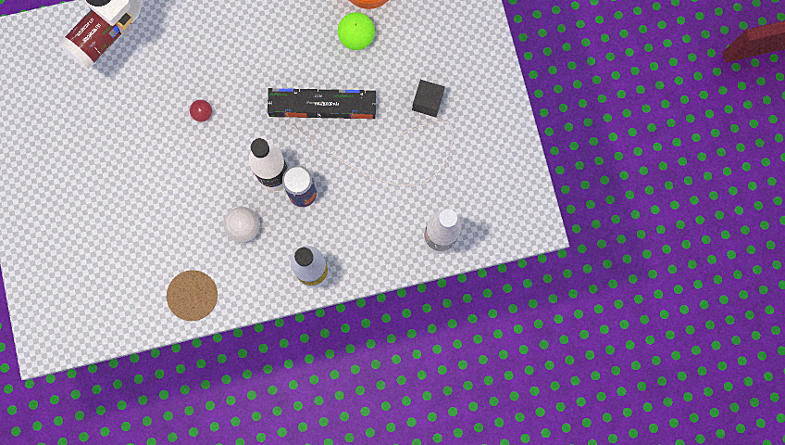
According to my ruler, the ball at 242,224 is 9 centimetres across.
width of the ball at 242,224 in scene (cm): 9
